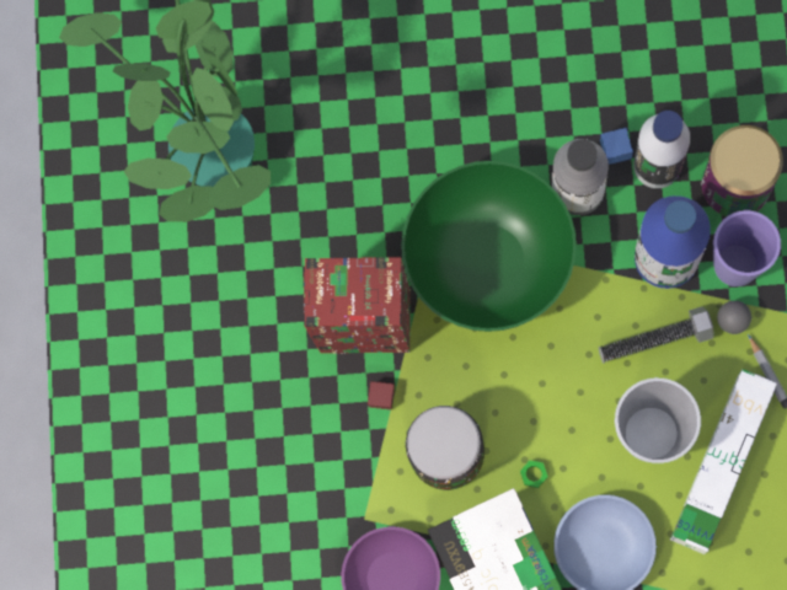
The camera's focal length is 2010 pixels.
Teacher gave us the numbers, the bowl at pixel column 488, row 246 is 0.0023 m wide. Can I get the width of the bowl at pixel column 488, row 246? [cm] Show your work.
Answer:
0.0023 m can't be right, so I'll go by the picture.
Depth ~ 209.4 cm
Edges: (428, 306), (549, 185)
Size in the image = sqrt((549 - 428)**2 + (306 - 185)**2) = 171 px
True size = depth * size in the image / focal length = 209.4 * 171 / 2010 = 17.8 cm
